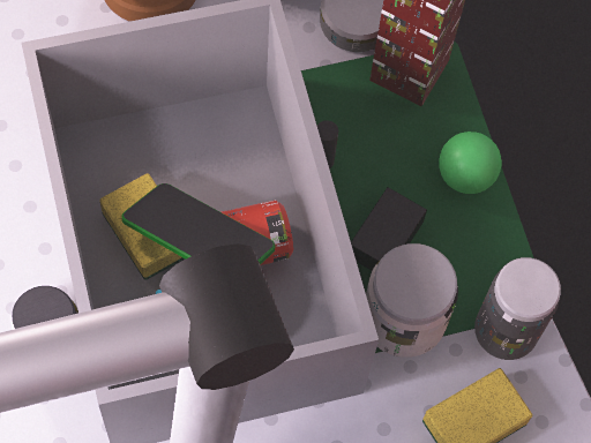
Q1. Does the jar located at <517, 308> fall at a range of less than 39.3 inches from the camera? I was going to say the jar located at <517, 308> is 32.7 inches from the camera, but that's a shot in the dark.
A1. nope

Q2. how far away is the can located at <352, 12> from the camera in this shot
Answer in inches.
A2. 64

